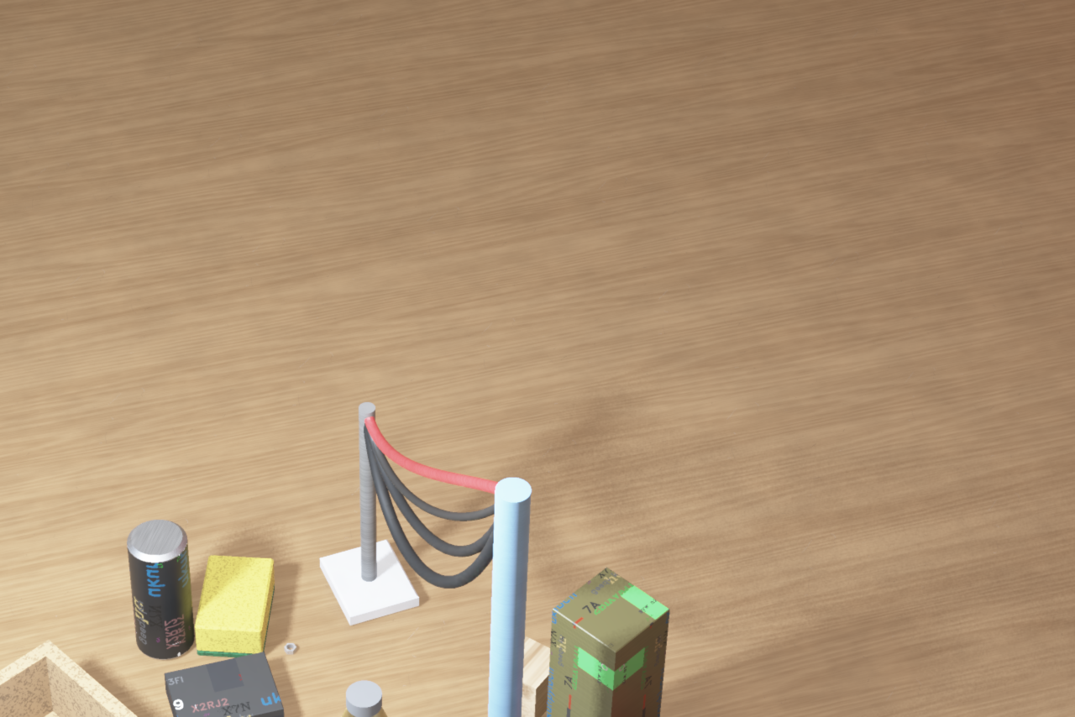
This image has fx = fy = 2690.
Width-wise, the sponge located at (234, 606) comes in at 0.06 m.
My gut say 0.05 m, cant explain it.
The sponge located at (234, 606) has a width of 0.06 m.
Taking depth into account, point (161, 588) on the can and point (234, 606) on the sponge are 0.09 m apart.
